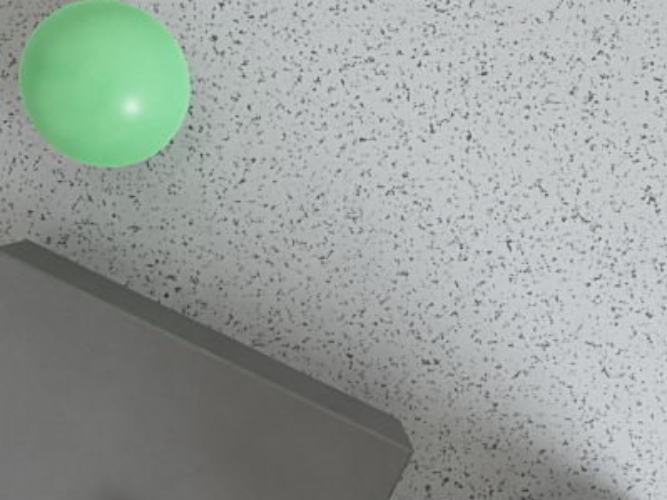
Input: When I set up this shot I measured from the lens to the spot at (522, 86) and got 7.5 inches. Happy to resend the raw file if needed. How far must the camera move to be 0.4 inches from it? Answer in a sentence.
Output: That comes to 7.1 inches.
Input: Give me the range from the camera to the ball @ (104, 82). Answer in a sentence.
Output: That's 5.7 inches.
